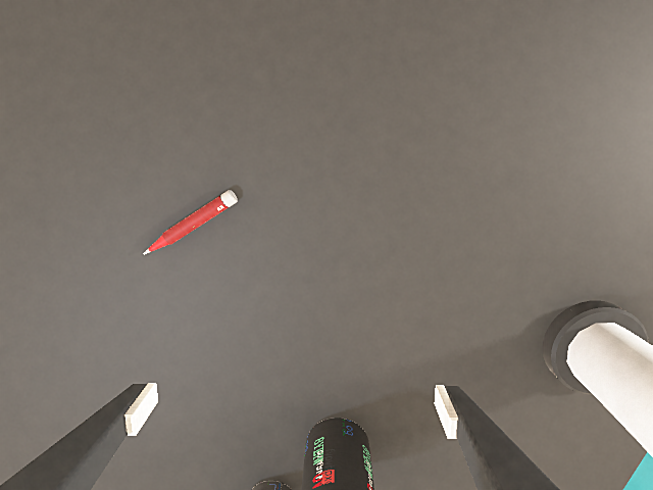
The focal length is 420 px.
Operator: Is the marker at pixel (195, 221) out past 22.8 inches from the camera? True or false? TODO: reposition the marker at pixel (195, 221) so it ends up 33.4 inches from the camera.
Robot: false
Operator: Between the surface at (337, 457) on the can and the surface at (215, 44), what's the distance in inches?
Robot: 14.7
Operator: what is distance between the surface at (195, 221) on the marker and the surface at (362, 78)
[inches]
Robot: 7.6
